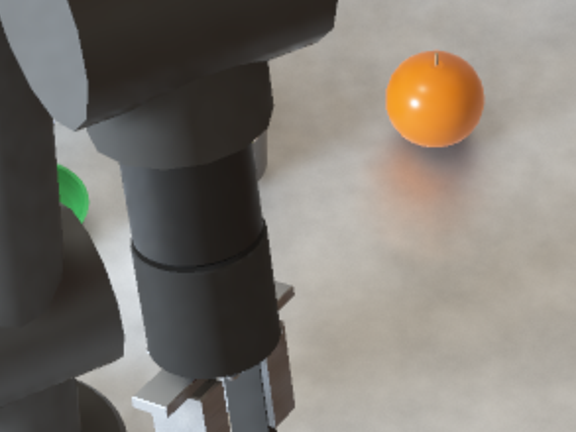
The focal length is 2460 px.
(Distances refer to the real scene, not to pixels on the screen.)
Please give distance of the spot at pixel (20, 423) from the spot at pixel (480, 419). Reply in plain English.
About 302 mm apart.

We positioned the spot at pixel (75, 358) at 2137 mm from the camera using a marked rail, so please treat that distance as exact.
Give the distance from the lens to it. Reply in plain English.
The depth is 2137 mm.

